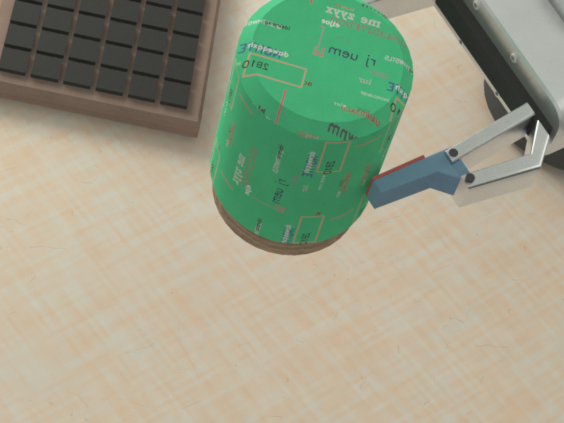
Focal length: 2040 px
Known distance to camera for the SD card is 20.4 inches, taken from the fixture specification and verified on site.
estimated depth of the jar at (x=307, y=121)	35.5 inches
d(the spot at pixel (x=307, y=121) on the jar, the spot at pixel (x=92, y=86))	12.2 inches
